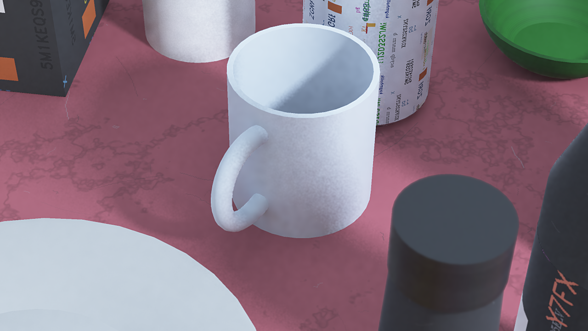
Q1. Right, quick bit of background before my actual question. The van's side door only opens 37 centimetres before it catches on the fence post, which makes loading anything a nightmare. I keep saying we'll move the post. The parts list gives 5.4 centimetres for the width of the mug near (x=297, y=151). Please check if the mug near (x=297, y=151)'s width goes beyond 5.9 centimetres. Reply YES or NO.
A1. NO.

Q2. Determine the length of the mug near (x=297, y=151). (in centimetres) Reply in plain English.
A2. It's 8.1 centimetres long.

